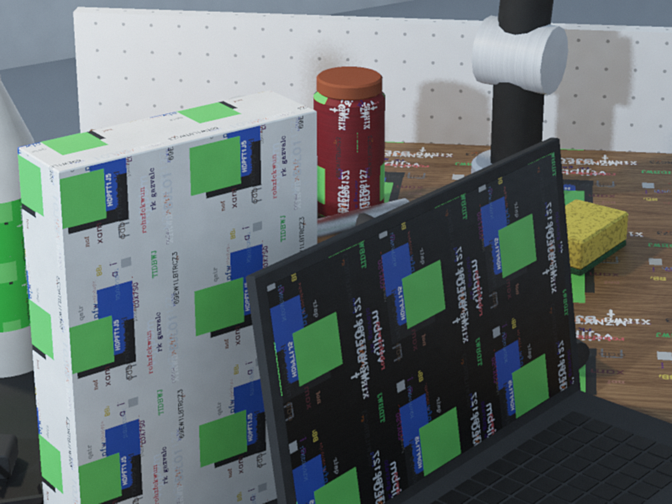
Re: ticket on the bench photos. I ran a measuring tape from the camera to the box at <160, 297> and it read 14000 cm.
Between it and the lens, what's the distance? 14000 cm can't be right. It looks like about 116.7 cm.
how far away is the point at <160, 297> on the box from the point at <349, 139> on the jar About 58 cm
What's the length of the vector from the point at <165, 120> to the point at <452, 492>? About 33.3 cm
